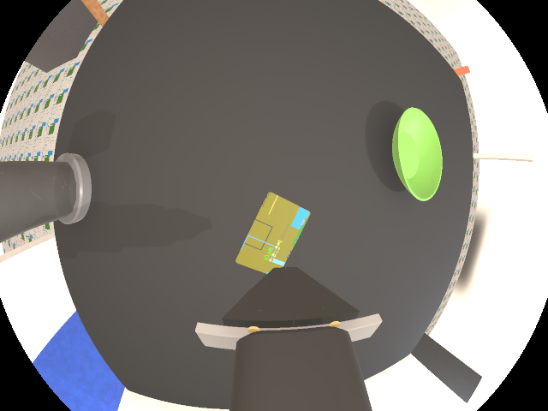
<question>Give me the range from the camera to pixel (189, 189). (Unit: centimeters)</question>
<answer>Around 16.8cm</answer>
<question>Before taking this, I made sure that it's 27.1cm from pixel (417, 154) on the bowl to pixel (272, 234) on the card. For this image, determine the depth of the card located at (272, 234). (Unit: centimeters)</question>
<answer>Around 19.2cm</answer>
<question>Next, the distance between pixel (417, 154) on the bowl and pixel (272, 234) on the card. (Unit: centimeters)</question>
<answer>27.1cm</answer>
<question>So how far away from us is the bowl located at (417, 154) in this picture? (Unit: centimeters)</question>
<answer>Around 22.6cm</answer>
